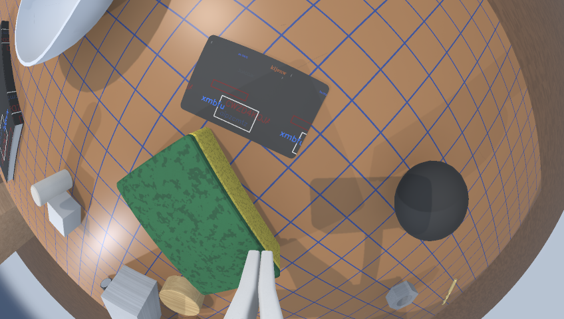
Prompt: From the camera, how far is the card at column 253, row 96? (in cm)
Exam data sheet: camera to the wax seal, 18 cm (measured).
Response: 12.8 cm

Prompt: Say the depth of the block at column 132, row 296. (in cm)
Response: 14.6 cm

